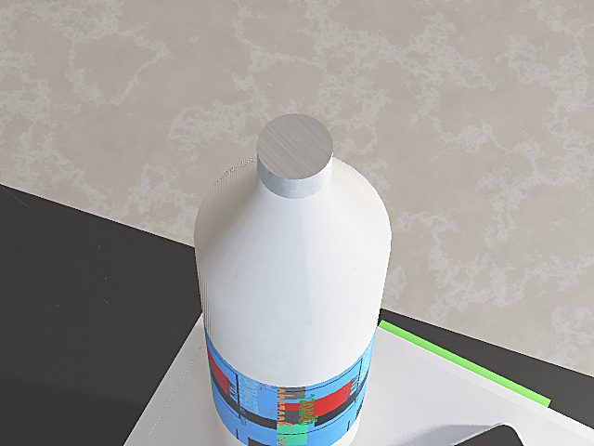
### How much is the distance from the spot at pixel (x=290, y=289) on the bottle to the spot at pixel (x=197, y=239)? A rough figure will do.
The distance is about 5 cm.

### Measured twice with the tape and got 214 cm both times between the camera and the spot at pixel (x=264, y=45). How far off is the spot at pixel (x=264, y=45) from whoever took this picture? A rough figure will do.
From what you told me, 214 cm.

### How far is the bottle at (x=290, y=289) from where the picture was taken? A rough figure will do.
The depth is 56 cm.

